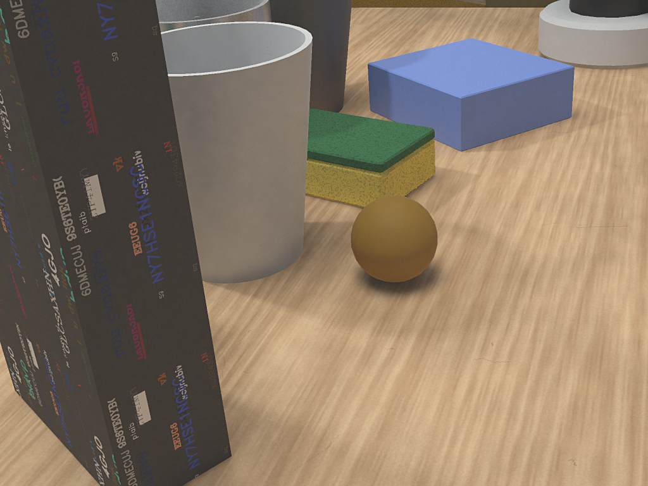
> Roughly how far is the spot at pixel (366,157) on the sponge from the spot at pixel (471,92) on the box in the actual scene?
Approximately 10.5 cm.
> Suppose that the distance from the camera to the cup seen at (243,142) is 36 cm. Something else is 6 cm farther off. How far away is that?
That would be 42 cm.
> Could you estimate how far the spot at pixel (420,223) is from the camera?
36.9 cm from the camera.
